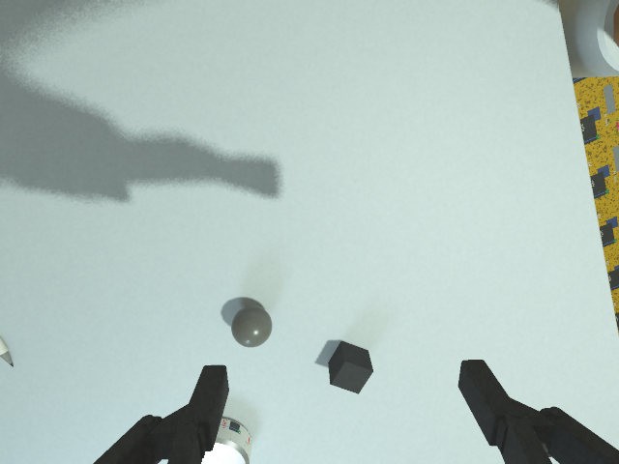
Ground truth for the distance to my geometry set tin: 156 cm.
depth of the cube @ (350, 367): 38 cm.
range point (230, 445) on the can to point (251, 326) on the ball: 18 cm.
